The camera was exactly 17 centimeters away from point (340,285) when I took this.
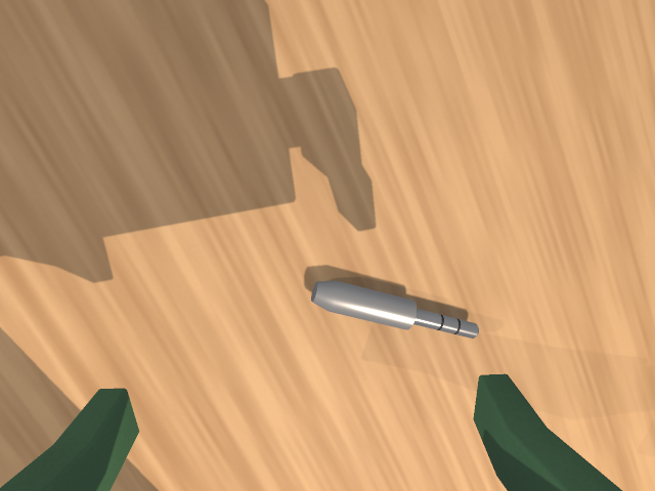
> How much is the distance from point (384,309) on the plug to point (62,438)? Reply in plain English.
As the crow flies, point (384,309) on the plug to point (62,438) is 11.3 centimeters.
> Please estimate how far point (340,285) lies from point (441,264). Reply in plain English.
A straight line from point (340,285) to point (441,264) would be 4.8 centimeters long.
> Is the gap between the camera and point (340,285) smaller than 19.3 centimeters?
Yes.
